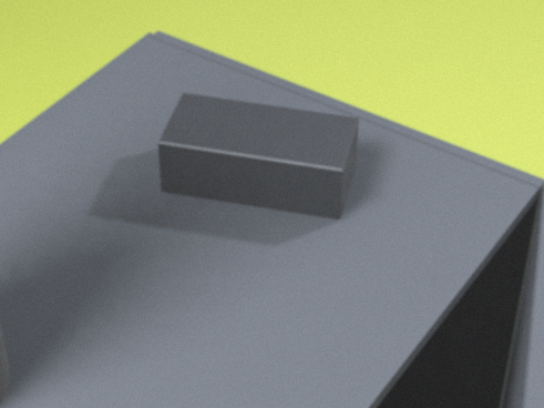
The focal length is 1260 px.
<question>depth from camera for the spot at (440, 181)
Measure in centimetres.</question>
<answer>58.9 cm</answer>
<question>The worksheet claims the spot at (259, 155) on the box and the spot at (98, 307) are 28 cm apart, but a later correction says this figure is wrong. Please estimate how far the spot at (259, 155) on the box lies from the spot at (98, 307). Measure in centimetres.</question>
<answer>9.7 cm</answer>
